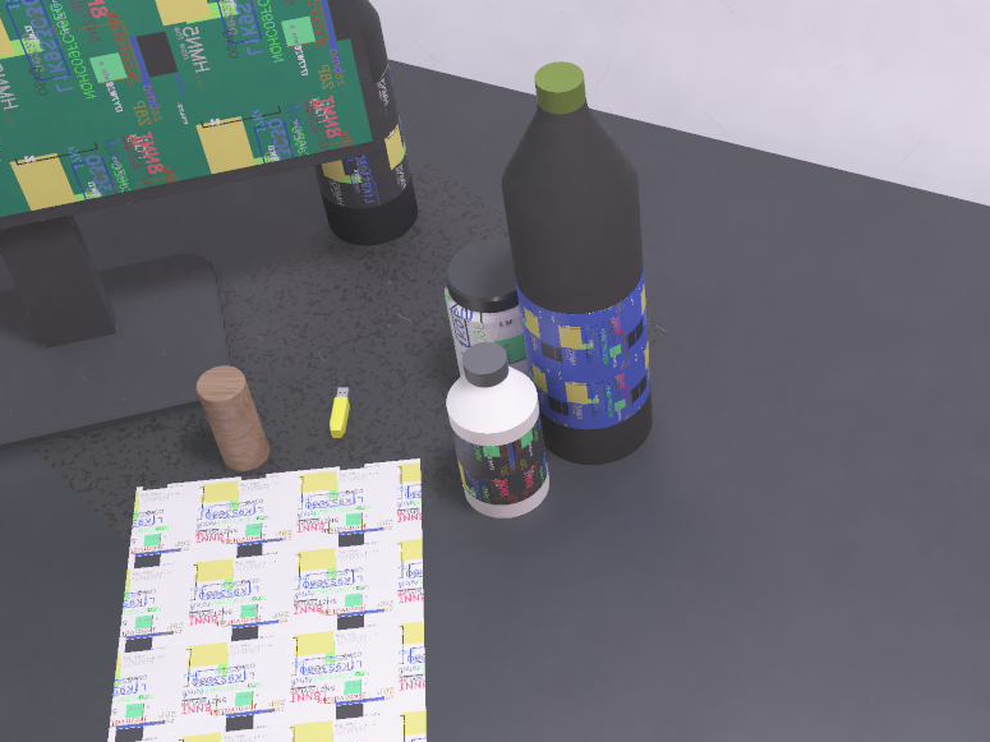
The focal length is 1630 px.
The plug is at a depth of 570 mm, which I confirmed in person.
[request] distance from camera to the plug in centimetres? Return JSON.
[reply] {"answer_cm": 57}
